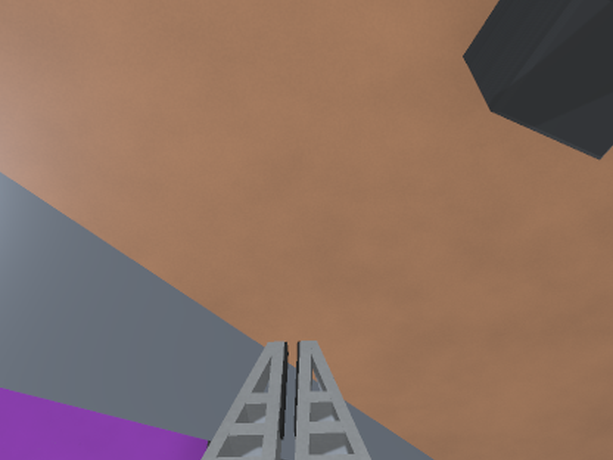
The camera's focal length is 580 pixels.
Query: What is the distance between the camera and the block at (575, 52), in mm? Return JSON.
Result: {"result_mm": 126}
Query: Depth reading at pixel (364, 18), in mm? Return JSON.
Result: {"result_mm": 155}
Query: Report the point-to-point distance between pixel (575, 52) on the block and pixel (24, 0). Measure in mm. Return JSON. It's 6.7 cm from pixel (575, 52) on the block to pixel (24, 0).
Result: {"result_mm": 67}
